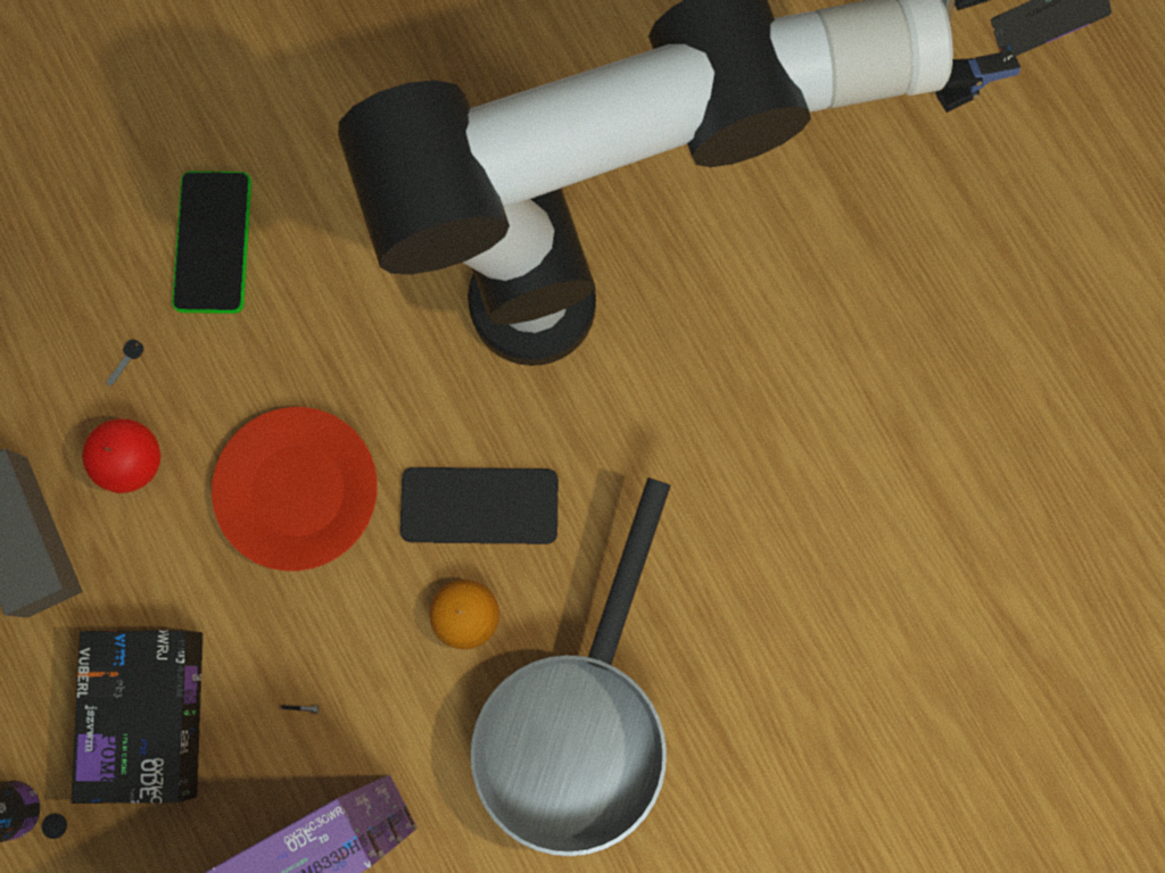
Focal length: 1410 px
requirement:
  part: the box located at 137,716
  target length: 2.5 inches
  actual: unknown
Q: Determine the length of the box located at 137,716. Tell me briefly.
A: Roughly 6 inches at its longest.
